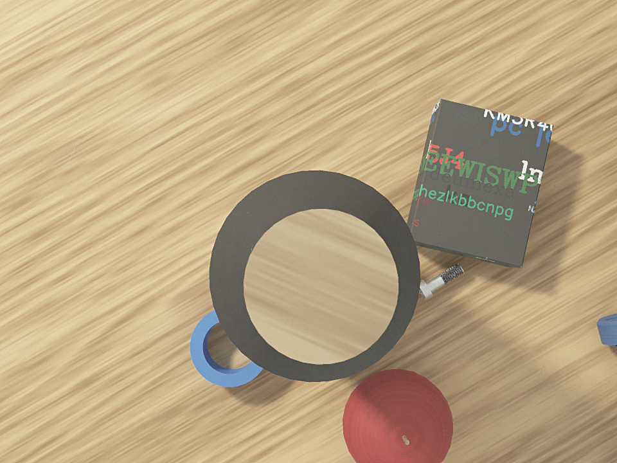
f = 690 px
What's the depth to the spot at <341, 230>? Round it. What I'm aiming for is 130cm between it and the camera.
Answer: ~13cm
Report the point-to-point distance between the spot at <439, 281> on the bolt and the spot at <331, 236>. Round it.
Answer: ~30cm
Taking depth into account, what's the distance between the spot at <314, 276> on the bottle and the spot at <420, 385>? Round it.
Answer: ~27cm
